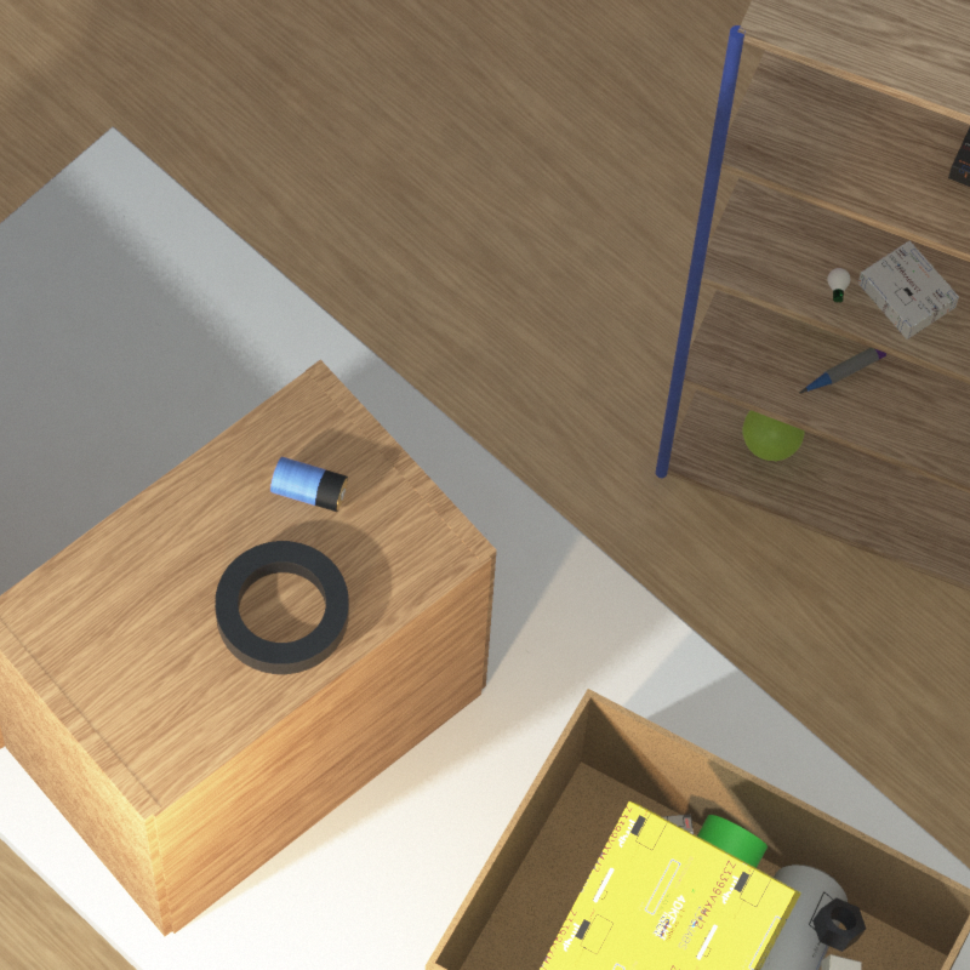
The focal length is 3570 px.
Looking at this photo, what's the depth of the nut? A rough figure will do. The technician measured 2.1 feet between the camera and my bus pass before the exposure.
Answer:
10 feet
